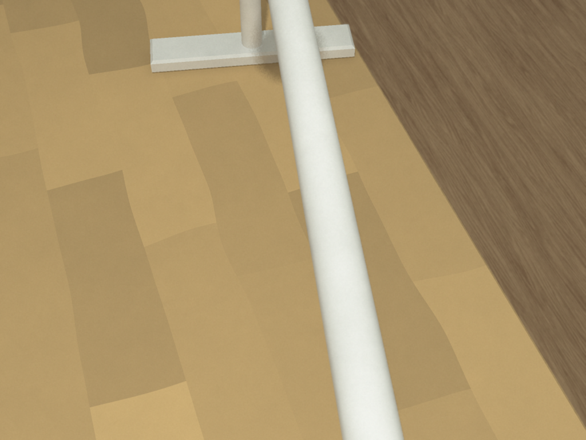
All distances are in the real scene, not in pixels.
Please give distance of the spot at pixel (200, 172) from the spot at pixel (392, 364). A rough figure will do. About 20cm.
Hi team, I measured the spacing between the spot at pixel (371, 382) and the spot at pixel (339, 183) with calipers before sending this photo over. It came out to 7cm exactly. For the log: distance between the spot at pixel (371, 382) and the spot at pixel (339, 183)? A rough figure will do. I'll go with the given 7cm.
